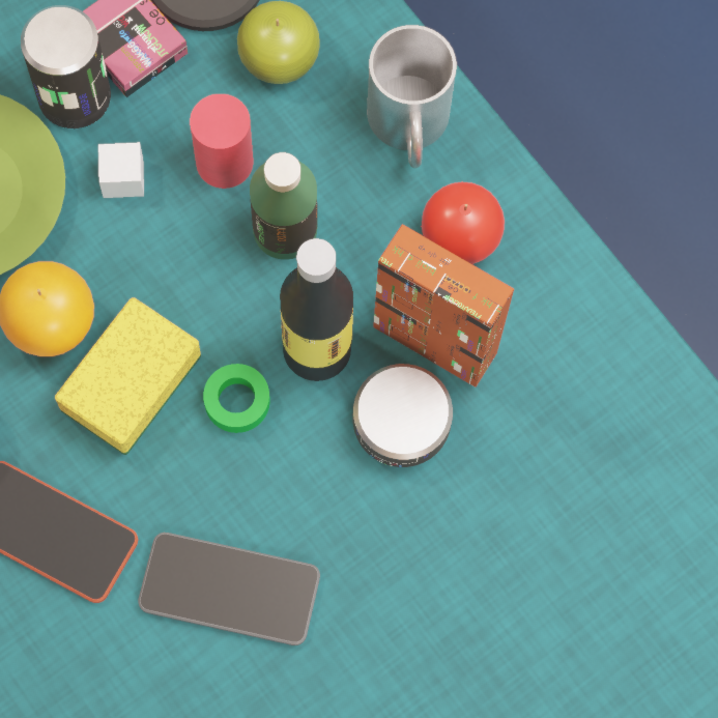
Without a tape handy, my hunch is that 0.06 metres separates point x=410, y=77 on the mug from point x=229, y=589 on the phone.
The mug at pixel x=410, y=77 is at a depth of 1.87 metres.
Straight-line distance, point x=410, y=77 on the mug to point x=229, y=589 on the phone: 0.5 metres.
